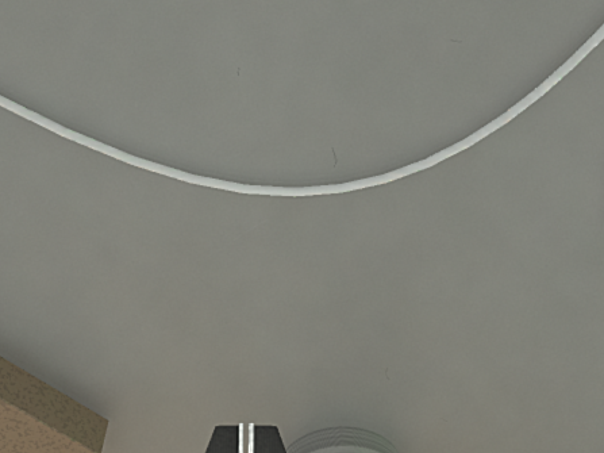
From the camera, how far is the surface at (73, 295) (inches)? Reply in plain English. The camera is 17.7 inches from the surface at (73, 295).
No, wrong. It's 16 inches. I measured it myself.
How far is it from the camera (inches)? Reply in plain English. The camera is 16 inches from the surface at (73, 295).
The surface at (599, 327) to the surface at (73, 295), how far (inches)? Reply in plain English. 11.8 inches
